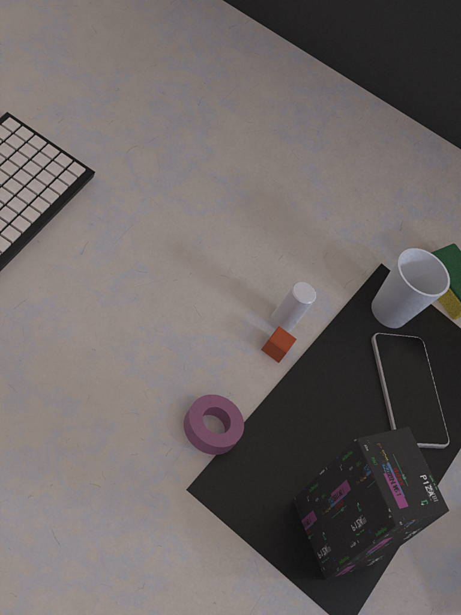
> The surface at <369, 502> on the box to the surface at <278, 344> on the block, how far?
Approx. 256 millimetres
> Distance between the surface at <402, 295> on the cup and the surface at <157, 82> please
Approx. 449 millimetres
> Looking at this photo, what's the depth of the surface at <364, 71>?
Approx. 1457 millimetres
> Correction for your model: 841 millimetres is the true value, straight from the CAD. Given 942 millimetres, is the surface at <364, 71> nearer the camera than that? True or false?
True
